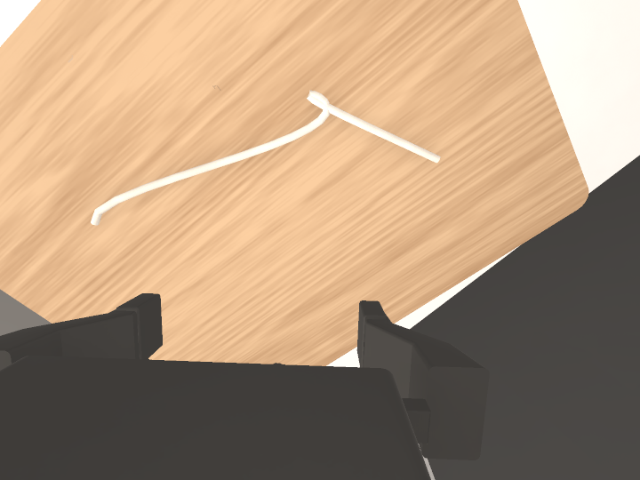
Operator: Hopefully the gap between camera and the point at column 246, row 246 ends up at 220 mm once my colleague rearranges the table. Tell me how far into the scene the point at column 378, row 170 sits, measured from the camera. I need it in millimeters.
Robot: ~242 mm.
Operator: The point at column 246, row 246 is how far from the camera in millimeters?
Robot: ~260 mm.
